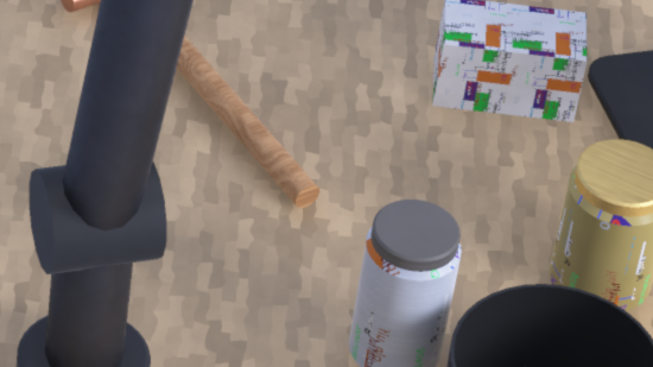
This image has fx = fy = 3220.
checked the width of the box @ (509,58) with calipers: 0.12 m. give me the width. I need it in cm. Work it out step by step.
True size = 12.0 cm (given)
There's nothing to calculate: the width is 12.0 cm.
